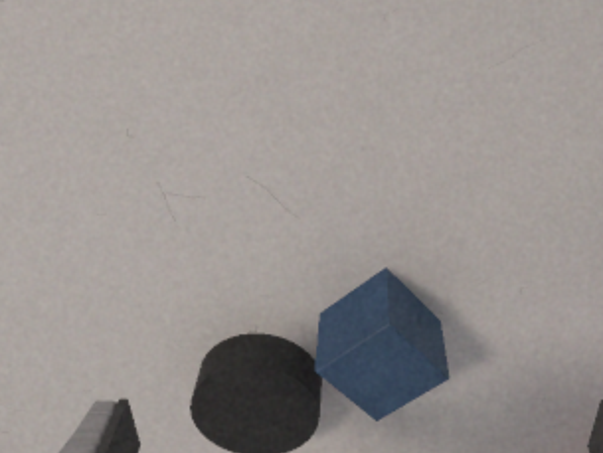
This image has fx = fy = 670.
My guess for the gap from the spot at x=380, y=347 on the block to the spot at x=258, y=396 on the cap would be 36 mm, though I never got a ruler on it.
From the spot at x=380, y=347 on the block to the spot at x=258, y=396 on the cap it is 48 mm.
